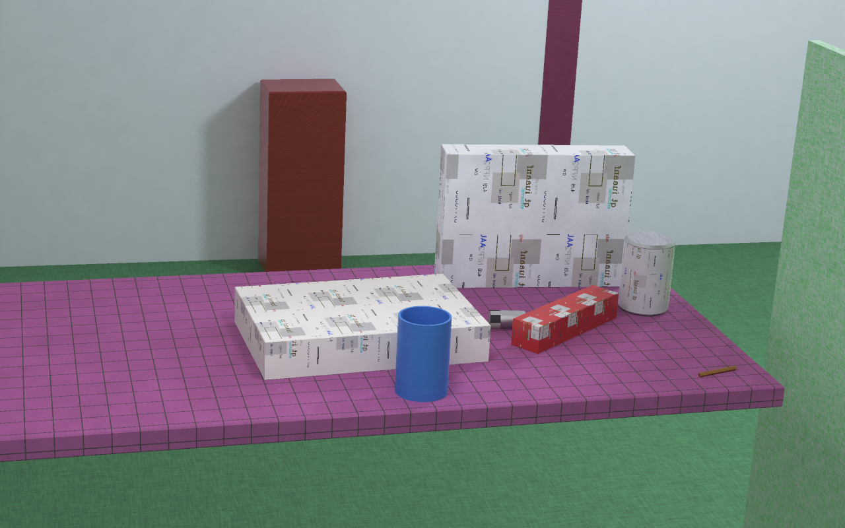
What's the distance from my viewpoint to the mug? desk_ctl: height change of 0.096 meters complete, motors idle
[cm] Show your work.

Actual size ≈ 12.3 cm
Edges: (420, 401), (425, 306)
Apparent size = sqrt((425 - 420)^2 + (401 - 306)^2) = 95 px
Focal length ≈ 1510 px
Depth = focal length * actual size / apparent size = 1510 * 12.3 / 95 = 195.5 cm
